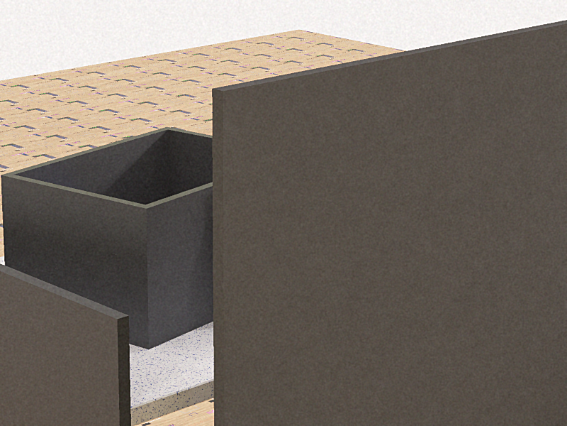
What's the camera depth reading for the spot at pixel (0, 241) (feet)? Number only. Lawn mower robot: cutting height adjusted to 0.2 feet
18.4
